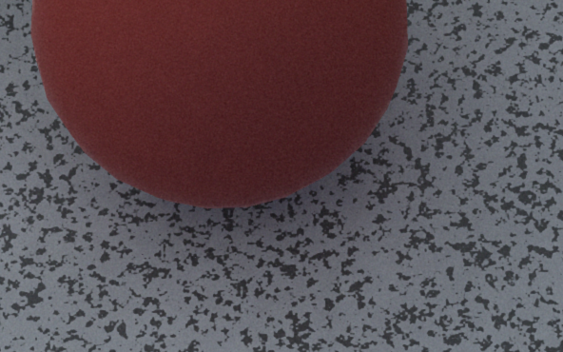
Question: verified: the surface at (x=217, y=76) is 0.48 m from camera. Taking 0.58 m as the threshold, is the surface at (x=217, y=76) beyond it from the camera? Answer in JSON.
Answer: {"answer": false}

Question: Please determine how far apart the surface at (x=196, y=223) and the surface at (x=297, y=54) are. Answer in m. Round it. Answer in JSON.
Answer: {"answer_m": 0.05}

